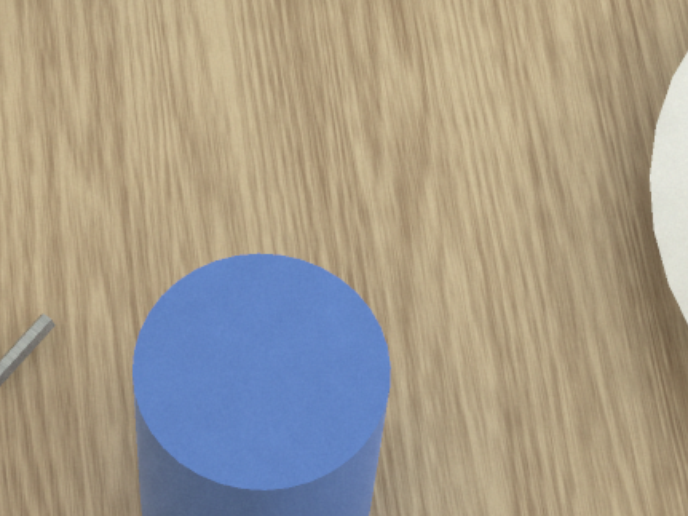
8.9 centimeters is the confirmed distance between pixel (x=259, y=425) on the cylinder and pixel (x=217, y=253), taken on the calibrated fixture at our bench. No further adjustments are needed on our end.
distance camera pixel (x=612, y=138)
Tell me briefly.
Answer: The camera is 54.5 centimeters from pixel (x=612, y=138).
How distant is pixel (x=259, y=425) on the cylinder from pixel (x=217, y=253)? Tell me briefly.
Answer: It comes to 8.9 centimeters.
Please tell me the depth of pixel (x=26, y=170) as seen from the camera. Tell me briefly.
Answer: That's 53.5 centimeters.
